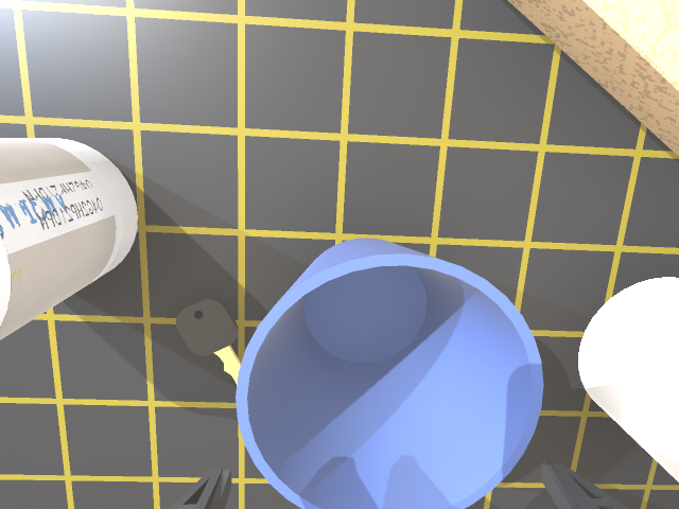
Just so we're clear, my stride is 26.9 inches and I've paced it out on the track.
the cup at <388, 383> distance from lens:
7.3 inches
